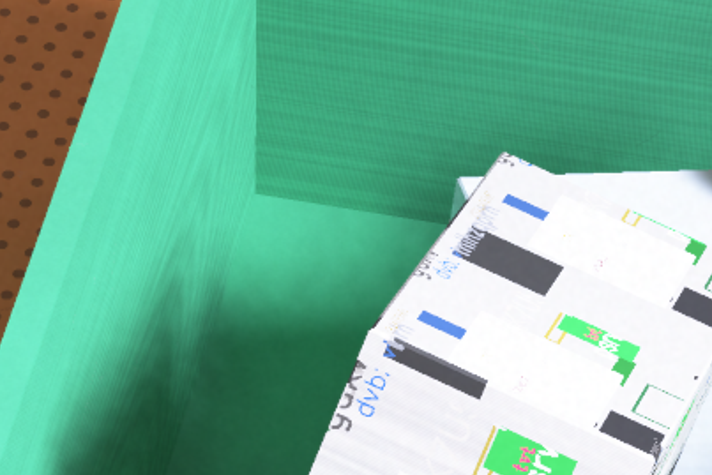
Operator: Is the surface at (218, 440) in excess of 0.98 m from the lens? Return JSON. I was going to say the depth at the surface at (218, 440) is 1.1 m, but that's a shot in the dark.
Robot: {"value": true}
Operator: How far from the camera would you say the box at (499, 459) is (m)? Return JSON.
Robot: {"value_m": 1.21}
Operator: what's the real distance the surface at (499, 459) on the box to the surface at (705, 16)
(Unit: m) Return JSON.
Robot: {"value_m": 0.27}
